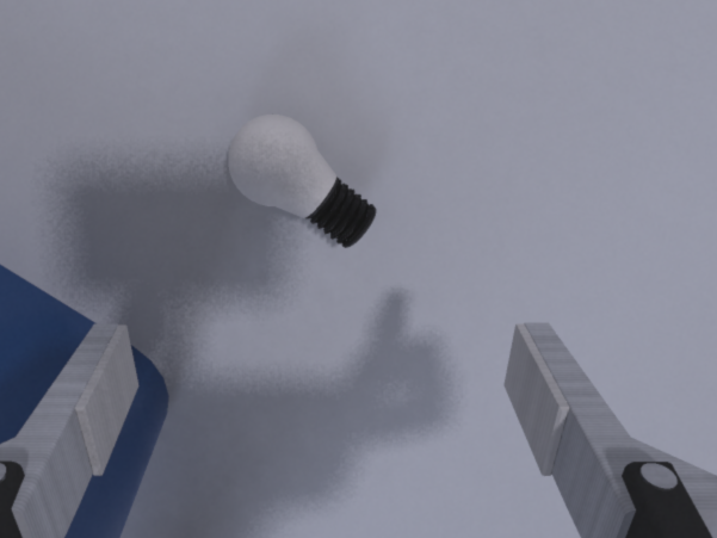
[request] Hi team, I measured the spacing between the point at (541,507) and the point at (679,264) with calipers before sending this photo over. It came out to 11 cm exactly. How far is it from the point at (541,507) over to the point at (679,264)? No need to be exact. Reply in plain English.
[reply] I get 11 cm.
